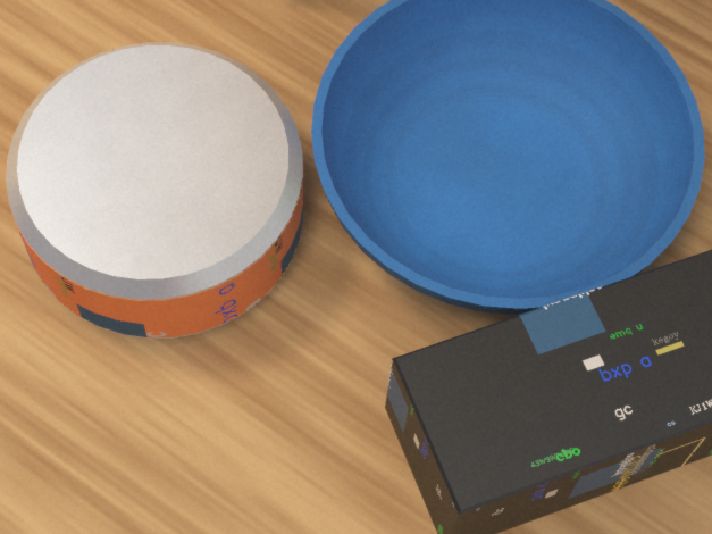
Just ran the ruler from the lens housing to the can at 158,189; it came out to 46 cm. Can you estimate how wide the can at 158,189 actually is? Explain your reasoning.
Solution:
Depth ≈ 46.0 cm (as stated)
Endpoints: (7, 190), (302, 190)
Size in the image = 302 − 7 = 295 px
Focal length ≈ 1360 px
Physical size = depth × size in the image ÷ focal length = 46.0 × 295 ÷ 1360 = 10.0 cm
